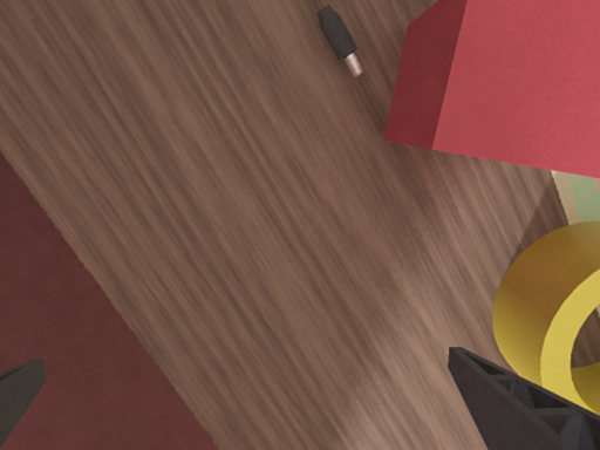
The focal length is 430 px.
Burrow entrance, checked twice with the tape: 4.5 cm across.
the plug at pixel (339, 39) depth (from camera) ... 19.9 cm
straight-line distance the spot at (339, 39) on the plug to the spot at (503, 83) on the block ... 8.5 cm
